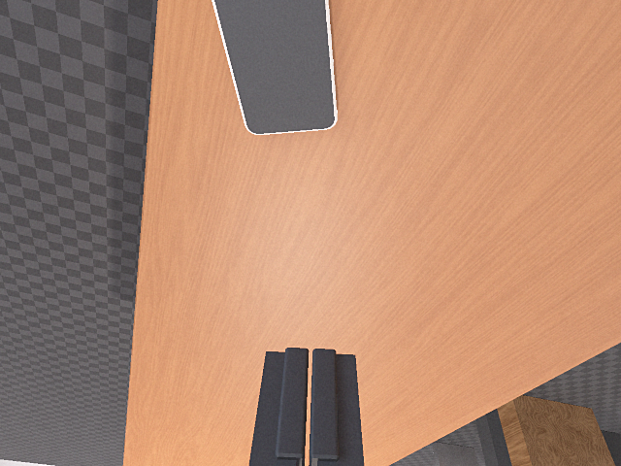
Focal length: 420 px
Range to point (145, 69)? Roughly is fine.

about 94 cm

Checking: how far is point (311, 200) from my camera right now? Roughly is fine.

about 40 cm

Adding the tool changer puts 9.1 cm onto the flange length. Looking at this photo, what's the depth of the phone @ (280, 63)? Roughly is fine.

about 29 cm

